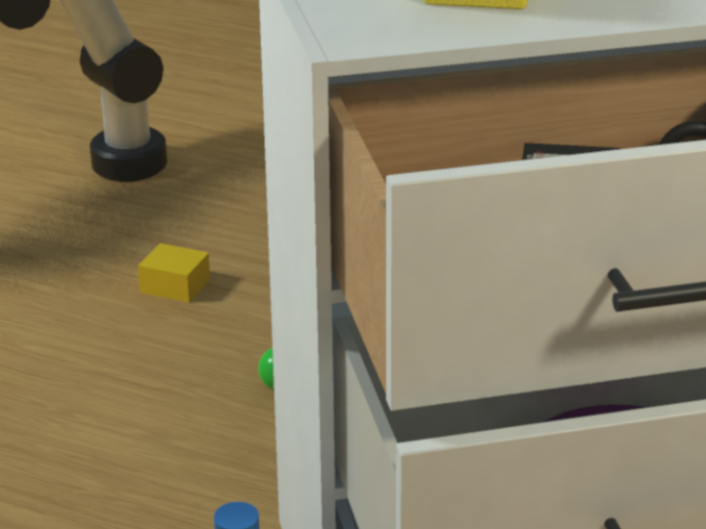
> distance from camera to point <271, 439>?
approximately 60.9 inches
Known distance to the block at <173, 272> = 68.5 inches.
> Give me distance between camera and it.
68.5 inches
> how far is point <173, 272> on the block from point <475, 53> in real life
approximately 29.2 inches
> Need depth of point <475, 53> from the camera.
approximately 41.7 inches
